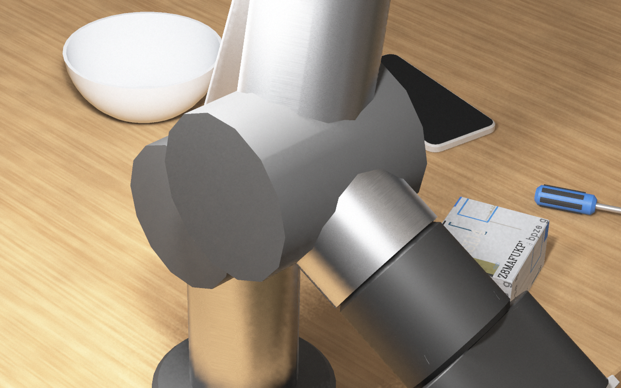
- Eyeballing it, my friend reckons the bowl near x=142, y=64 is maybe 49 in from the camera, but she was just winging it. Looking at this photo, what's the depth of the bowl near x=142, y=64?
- approximately 56.3 in
